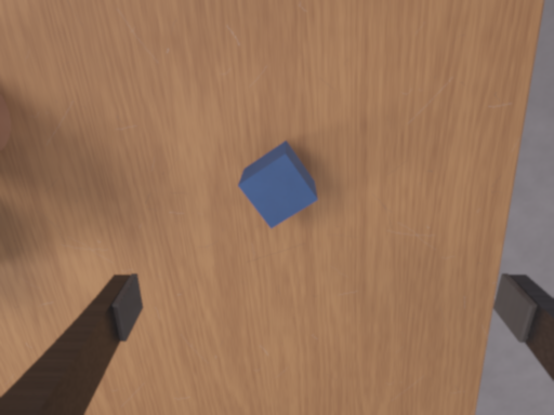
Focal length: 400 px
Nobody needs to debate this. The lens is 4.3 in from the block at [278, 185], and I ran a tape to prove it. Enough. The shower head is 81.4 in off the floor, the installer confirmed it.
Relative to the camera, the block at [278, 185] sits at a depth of 4.3 in.
